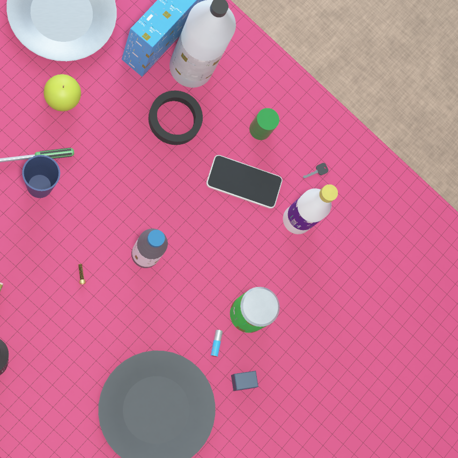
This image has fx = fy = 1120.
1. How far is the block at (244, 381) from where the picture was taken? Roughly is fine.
2.1 m
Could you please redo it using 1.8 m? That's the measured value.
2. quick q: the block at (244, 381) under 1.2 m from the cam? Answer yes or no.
no
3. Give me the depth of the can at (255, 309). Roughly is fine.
1.8 m
